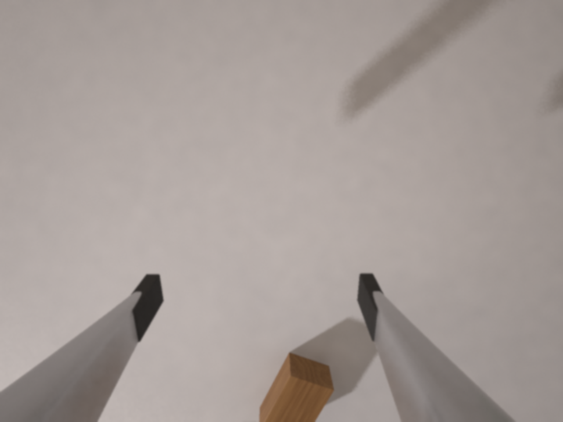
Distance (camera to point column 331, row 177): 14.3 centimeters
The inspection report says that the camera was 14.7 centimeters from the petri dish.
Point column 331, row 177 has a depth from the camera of 14.3 centimeters.
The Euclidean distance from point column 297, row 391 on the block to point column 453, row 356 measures 8.8 centimeters.
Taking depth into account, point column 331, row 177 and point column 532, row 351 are 15 centimeters apart.
